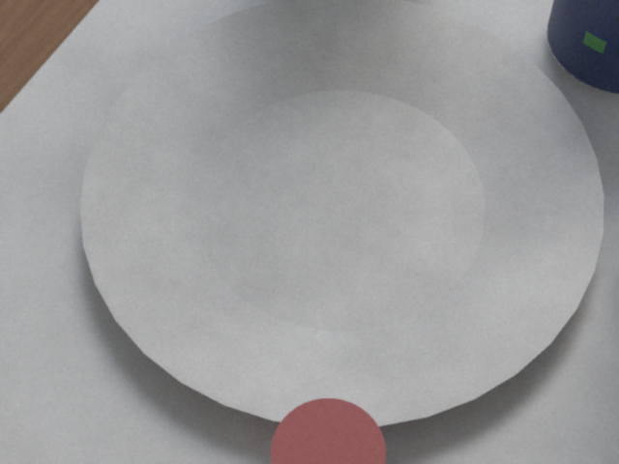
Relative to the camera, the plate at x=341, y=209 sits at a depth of 416 millimetres.
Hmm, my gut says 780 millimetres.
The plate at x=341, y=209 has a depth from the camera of 416 millimetres.
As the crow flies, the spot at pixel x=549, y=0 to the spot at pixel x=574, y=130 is 92 millimetres.
